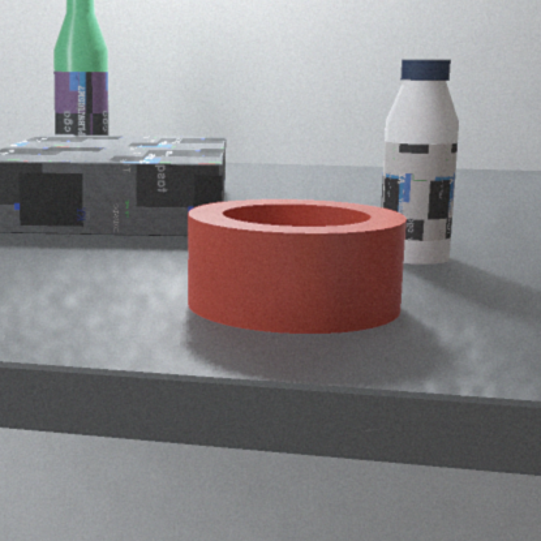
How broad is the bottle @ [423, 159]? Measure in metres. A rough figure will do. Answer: ~0.04 m.
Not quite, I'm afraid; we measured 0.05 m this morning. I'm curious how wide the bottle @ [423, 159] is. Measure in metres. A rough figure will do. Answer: 0.05 m.
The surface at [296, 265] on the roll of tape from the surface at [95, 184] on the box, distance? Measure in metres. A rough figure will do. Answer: ~0.32 m.
